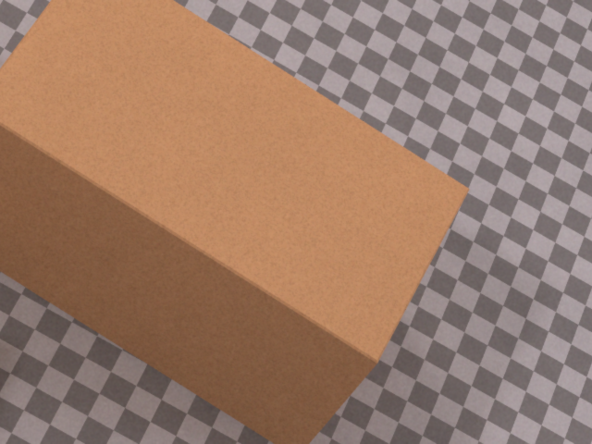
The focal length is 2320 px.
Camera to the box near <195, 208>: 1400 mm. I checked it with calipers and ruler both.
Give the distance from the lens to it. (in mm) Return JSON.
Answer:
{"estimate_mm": 1400}
